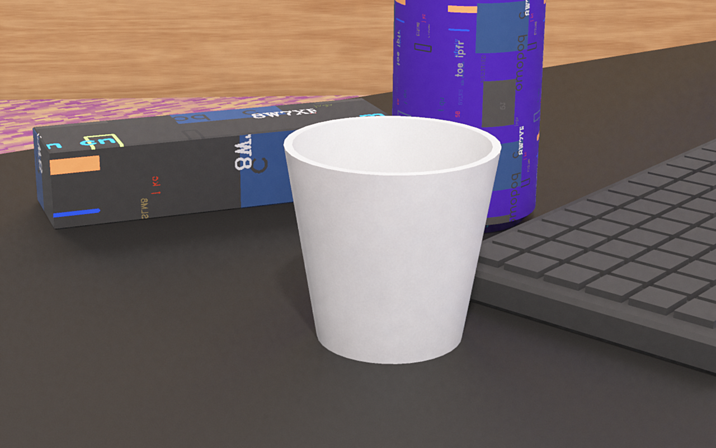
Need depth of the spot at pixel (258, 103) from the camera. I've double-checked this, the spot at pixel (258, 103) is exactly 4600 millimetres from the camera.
4600 millimetres
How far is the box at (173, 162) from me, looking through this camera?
899 millimetres
